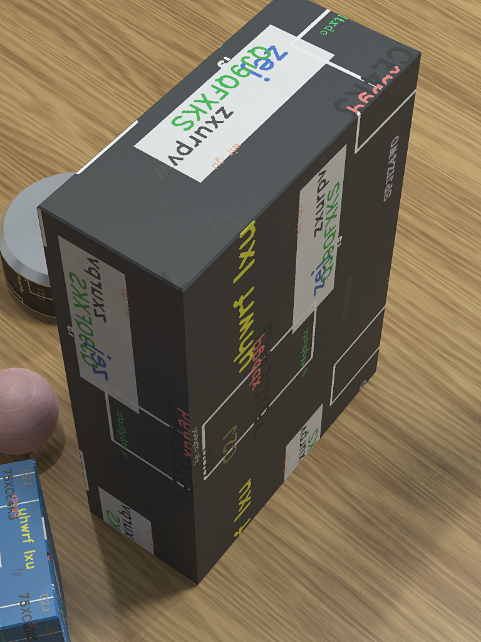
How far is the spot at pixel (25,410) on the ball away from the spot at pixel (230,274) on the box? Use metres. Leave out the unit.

0.196

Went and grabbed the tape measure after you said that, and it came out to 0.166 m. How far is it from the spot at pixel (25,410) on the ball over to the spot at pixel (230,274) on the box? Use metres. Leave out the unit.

0.166

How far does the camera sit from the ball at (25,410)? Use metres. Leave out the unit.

0.528

